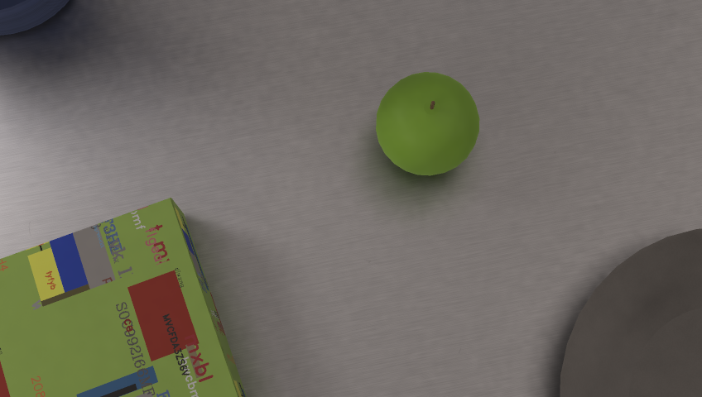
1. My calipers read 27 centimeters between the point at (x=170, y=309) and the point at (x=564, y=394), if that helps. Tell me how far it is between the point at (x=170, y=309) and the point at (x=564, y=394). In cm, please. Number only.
27
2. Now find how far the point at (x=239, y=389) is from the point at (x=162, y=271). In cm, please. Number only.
9.4
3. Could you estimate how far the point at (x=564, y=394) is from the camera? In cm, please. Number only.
60.1
